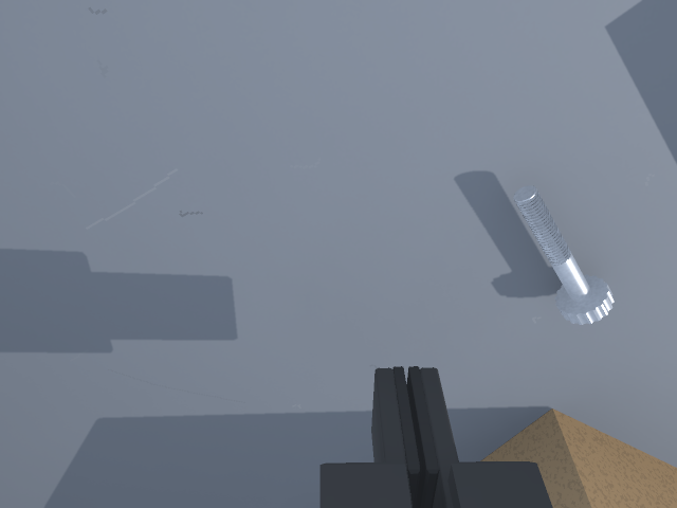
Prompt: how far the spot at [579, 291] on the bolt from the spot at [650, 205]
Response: 0.024 meters

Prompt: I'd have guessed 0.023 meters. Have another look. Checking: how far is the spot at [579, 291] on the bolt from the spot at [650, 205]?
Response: 0.024 meters

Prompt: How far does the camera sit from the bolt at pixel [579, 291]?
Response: 0.127 meters

